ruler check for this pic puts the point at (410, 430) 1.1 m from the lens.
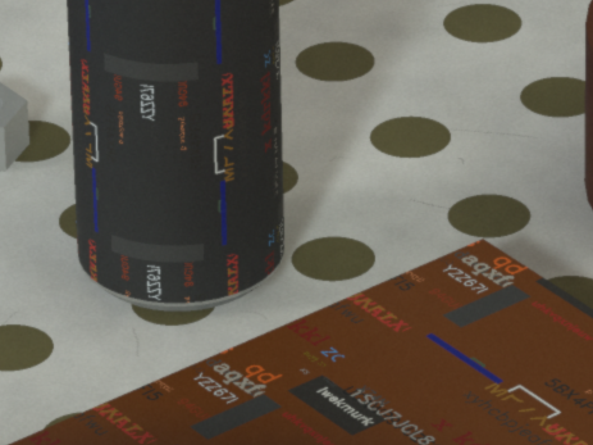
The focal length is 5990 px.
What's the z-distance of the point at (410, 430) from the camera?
1.1 m

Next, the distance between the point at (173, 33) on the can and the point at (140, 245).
approx. 0.05 m

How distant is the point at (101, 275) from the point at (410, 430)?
approx. 0.09 m

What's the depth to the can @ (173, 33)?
approx. 1.13 m

